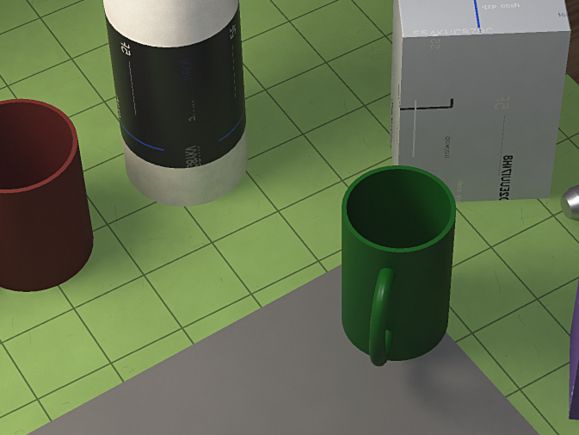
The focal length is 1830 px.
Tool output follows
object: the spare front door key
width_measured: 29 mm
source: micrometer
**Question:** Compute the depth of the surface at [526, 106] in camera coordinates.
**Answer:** 1209 mm

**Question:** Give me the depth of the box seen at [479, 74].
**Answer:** 1184 mm

